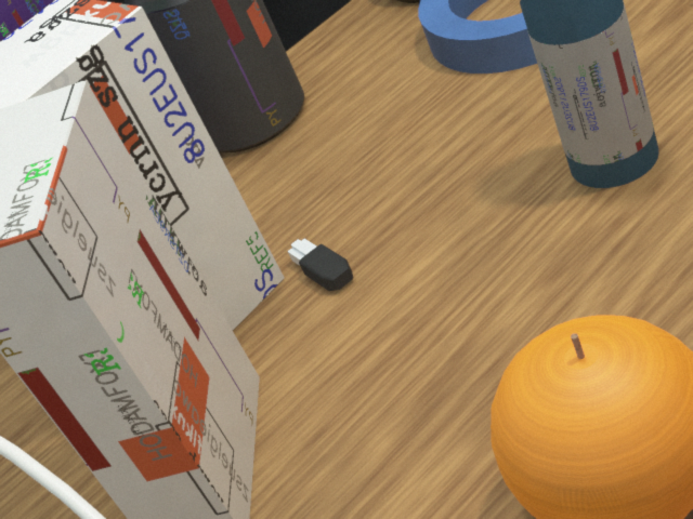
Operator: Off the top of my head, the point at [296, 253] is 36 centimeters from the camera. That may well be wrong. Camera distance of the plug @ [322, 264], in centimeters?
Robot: about 60.4 centimeters
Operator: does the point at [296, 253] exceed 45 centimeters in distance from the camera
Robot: yes
